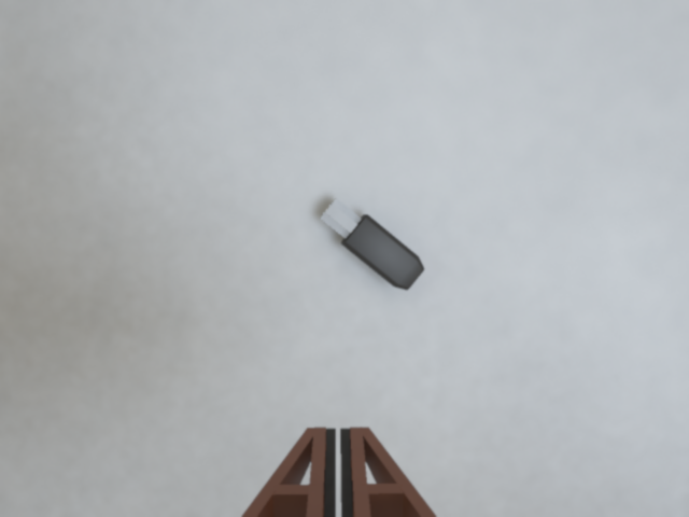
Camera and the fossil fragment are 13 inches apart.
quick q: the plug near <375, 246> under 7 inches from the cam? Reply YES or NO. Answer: NO
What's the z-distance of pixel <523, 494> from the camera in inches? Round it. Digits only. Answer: 11
